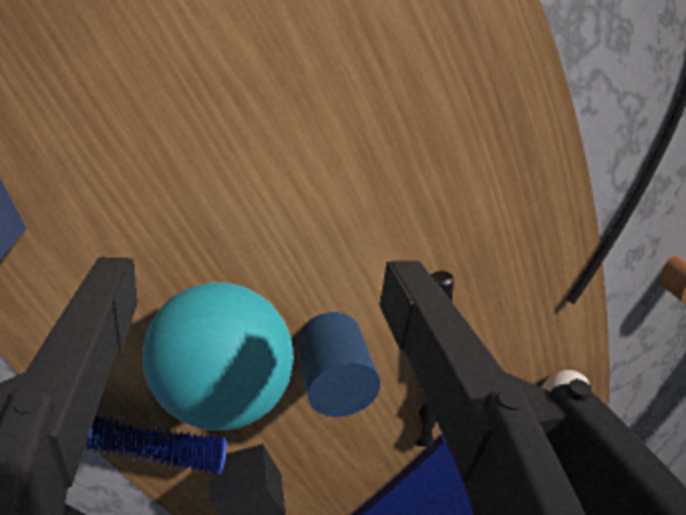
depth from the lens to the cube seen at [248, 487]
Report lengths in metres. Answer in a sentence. I'd estimate 0.221 meters.
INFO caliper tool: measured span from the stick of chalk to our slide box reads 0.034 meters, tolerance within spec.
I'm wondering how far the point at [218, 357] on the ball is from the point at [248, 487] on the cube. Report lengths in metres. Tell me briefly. Approximately 0.11 meters.
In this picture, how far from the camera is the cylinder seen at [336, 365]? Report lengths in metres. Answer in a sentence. The cylinder seen at [336, 365] sits about 0.182 meters away.
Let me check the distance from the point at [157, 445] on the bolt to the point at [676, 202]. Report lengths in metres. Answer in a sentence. I get 0.305 meters.
